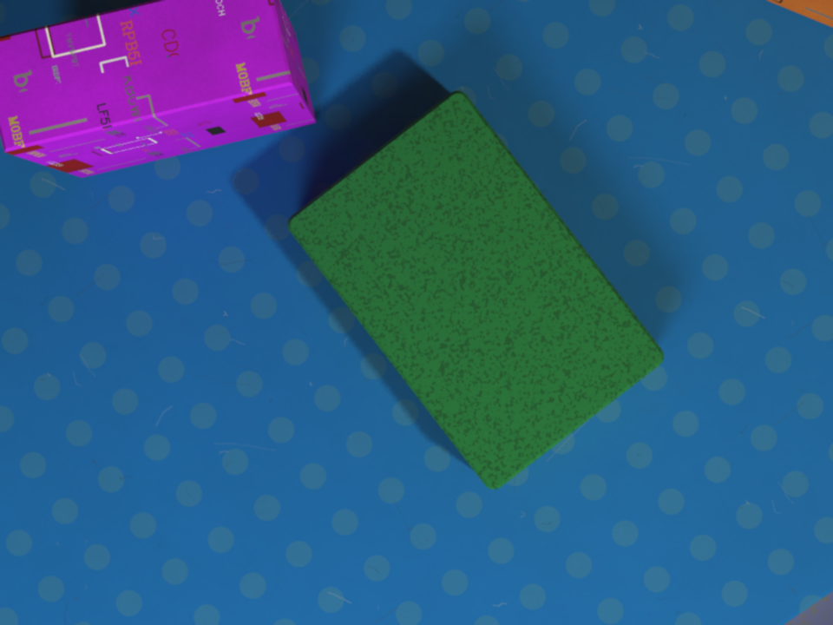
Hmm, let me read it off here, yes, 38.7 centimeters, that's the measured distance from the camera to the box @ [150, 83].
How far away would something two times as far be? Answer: It works out to 77.4 centimeters.
